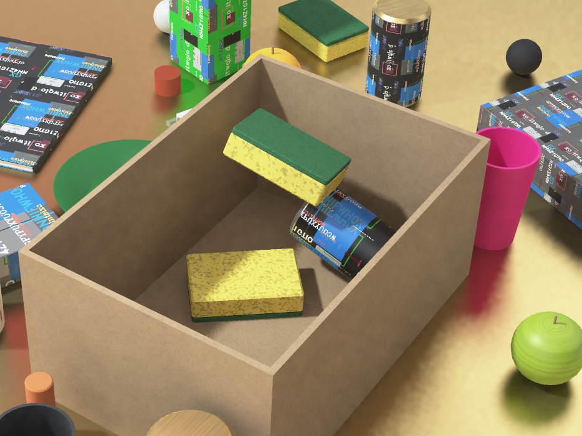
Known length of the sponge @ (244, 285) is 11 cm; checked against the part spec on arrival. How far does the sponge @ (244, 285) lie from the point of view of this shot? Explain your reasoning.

Real span = 11.0 cm (from the question)
Opposite edges: (187, 288), (301, 282)
Span in pixels = √((301 − 187)² + (288 − 282)²) = 114 px
Focal length ≈ 1430 px
Depth = focal length × real span ÷ span in pixels = 1430 × 11.0 ÷ 114 = 138.0 cm
